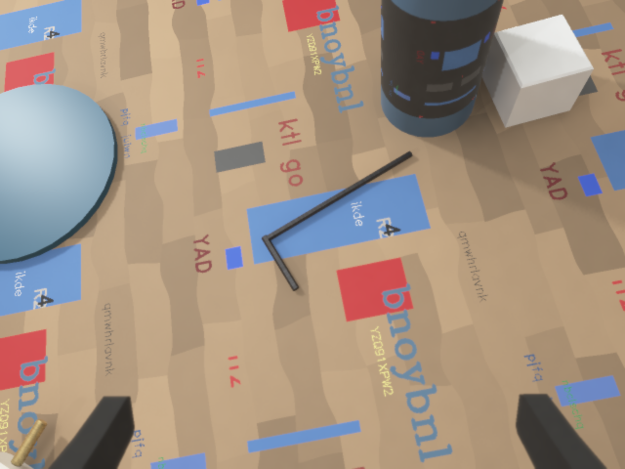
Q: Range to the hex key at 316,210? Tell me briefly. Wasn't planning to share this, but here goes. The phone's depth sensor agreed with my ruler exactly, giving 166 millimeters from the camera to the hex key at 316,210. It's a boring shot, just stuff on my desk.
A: 166 millimeters, as you mentioned.
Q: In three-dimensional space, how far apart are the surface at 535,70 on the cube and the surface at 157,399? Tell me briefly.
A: Straight line: 146 millimeters.
